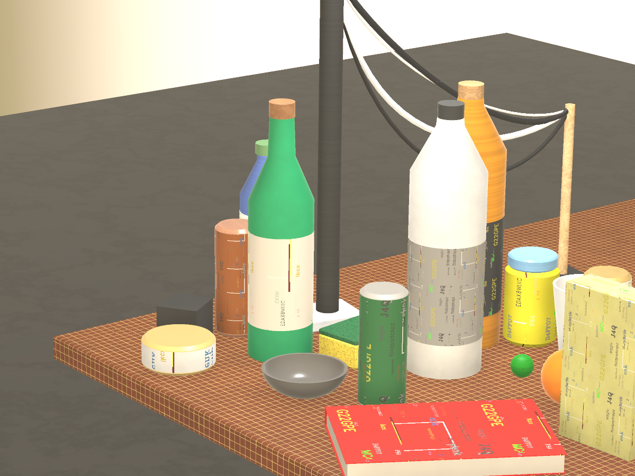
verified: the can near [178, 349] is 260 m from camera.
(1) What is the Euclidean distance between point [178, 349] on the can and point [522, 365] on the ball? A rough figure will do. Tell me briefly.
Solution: Straight line: 0.4 m.
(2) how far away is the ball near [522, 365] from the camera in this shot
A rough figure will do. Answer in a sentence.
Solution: That's 2.5 m.
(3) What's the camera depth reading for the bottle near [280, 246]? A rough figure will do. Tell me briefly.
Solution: Maybe 2.5 m.
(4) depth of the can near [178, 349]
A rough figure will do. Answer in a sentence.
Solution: About 2.5 m, going by the photo. Is 260 m a typo?
